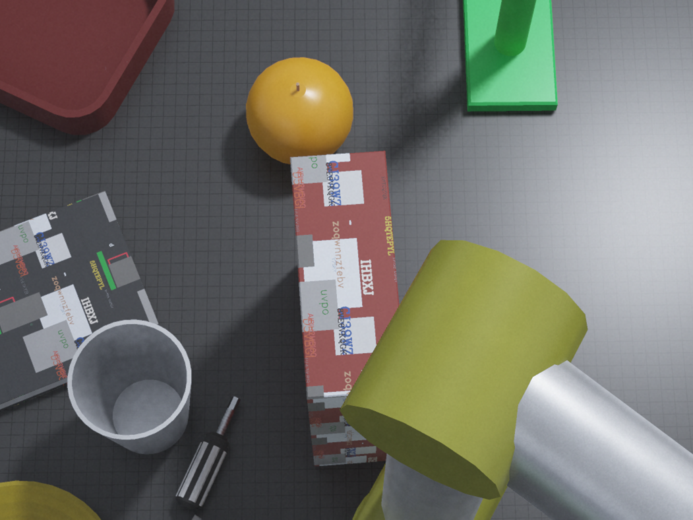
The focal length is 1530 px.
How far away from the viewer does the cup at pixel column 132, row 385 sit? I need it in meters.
Around 1.156 metres

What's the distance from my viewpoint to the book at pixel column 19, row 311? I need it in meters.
Around 1.161 metres

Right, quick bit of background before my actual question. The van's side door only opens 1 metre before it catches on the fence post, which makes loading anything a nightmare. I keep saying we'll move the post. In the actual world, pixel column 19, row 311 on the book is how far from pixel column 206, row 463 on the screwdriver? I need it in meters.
Around 0.186 metres

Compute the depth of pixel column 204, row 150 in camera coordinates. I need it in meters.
Around 1.223 metres

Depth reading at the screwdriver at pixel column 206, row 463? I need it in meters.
Around 1.12 metres

